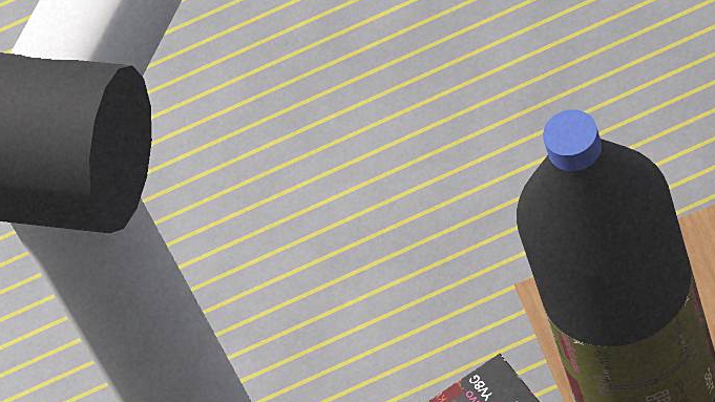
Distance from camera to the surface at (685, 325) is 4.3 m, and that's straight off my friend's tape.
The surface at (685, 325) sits 4.3 m from the camera.
